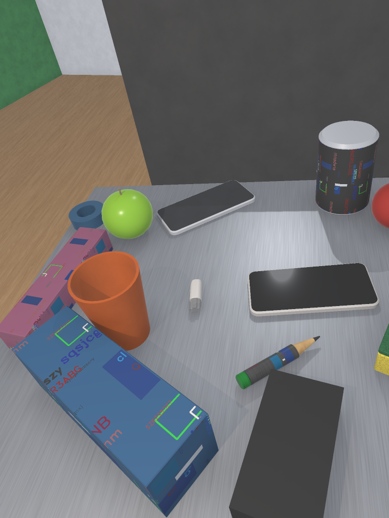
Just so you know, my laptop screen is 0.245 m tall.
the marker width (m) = 0.015
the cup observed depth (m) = 0.401
